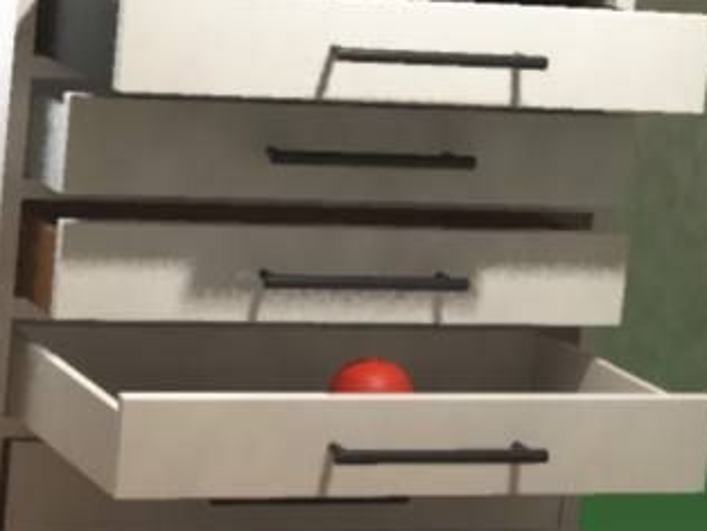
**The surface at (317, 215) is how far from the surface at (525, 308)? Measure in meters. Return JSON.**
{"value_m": 0.29}

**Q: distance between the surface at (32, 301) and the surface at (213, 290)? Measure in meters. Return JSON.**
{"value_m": 0.14}

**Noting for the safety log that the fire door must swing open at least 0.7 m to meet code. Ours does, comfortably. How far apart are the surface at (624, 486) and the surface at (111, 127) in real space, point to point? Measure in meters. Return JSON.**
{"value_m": 0.47}

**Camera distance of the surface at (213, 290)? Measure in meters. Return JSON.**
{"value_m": 2.61}

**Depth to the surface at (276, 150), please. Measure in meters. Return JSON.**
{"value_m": 2.59}

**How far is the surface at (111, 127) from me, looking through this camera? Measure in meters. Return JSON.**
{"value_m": 2.57}

